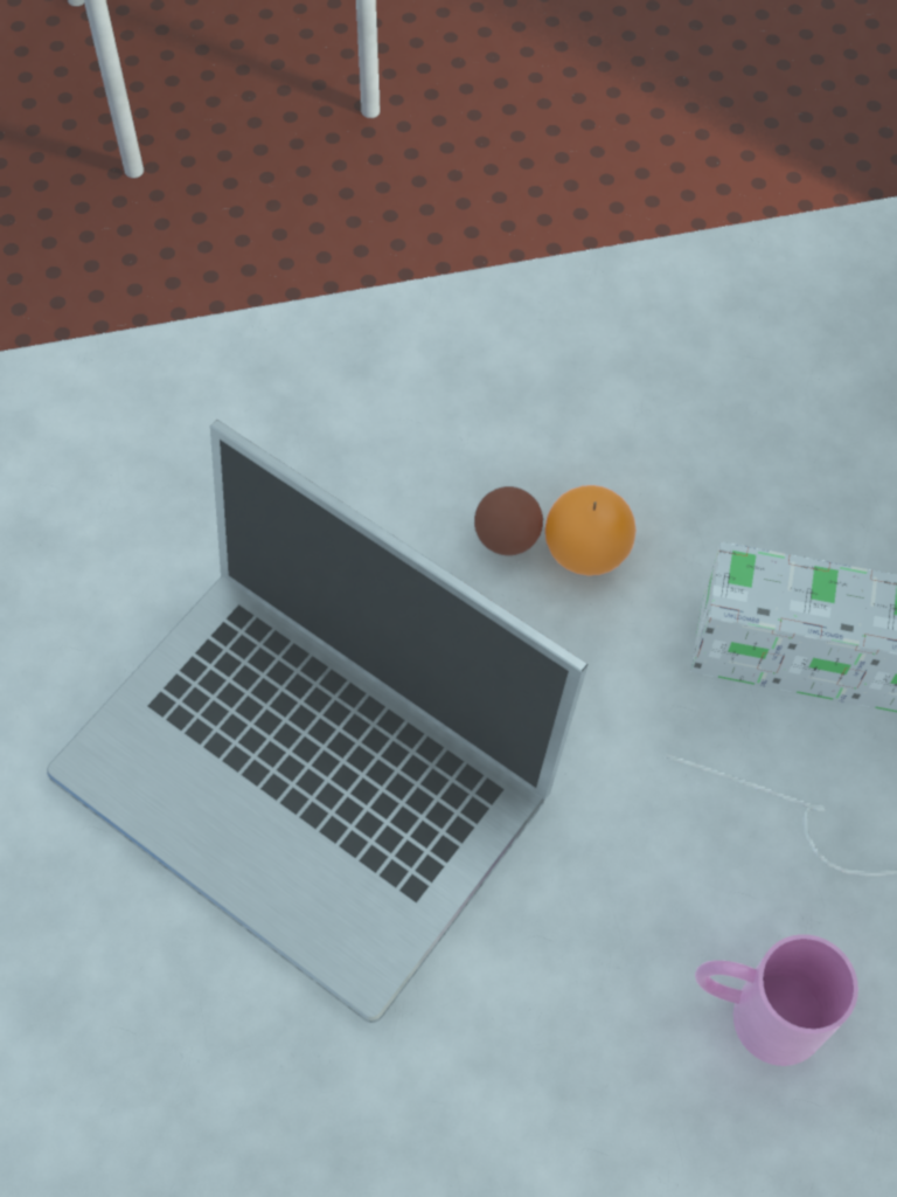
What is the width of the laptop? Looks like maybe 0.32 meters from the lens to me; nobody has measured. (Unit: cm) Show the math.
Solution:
Depth ≈ 127.7 cm
Edges: (166, 637), (501, 858)
Size in pixels = √((501 - 166)² + (858 - 637)²) = 401 px
Focal length ≈ 1650 px
True size = depth × size in pixels / focal length = 127.7 × 401 / 1650 = 31.0 cm
